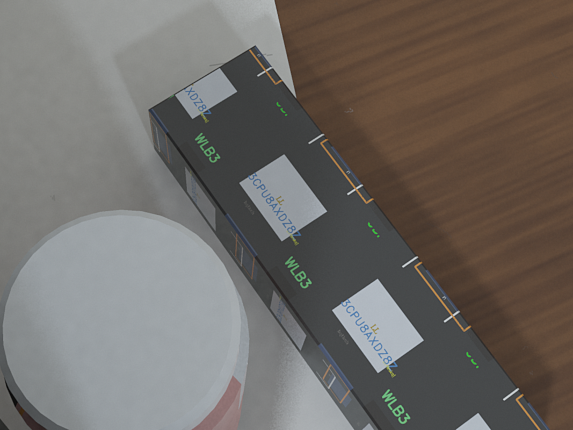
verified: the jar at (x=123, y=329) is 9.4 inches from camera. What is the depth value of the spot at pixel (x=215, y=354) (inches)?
9.4 inches.
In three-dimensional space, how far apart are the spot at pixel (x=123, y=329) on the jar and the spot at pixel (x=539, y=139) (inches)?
8.8 inches.
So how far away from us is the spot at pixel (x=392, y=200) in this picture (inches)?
15.5 inches.
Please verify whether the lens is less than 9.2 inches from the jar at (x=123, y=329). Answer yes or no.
No.
